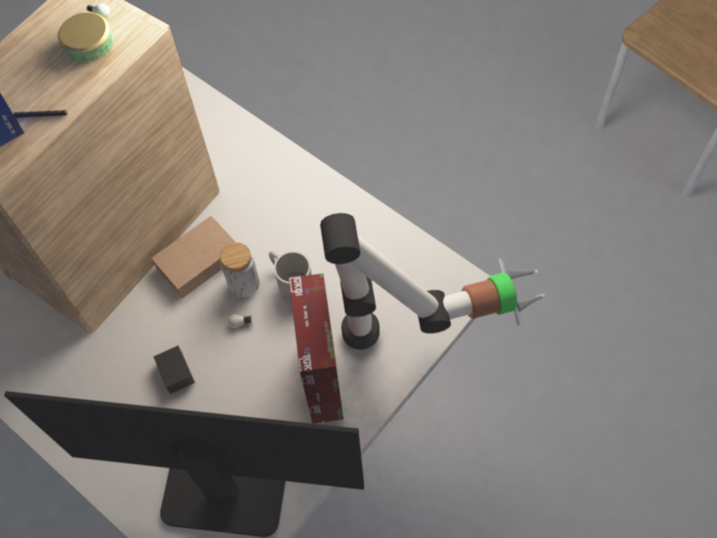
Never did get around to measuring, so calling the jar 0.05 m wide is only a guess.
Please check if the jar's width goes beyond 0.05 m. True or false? True
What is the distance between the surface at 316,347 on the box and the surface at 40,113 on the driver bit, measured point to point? ~0.58 m
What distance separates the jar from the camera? ~1.76 m
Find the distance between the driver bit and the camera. ~1.44 m
